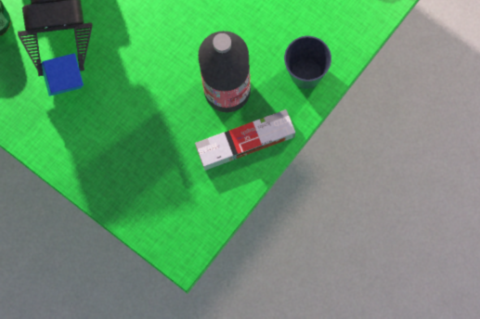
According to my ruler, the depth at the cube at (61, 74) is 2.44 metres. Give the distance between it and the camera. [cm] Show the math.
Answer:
Distance from the camera = 244.0 cm, as given
There's nothing to calculate: the depth is 244.0 cm.
